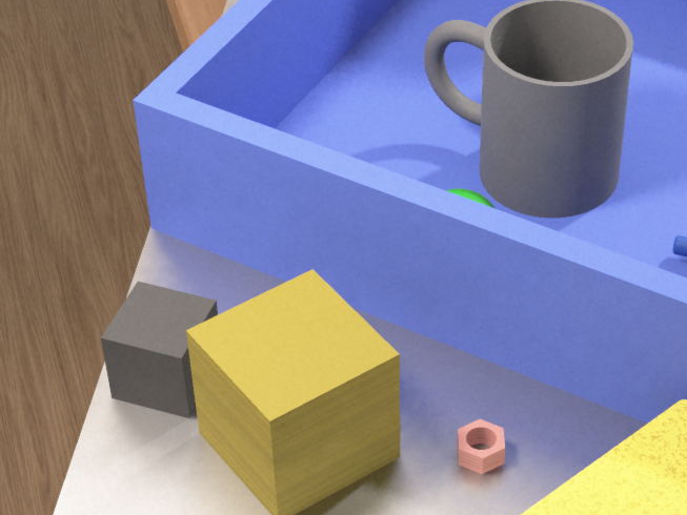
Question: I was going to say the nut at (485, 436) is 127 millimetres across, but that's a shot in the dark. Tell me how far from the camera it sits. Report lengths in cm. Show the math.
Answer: Actual size ≈ 1.9 cm
Endpoints: (458, 446), (504, 446)
Size in the image = 504 - 458 = 46 px
Focal length ≈ 1840 px
Distance from the camera = focal length × actual size / size in the image = 1840 × 1.9 / 46 = 76.0 cm
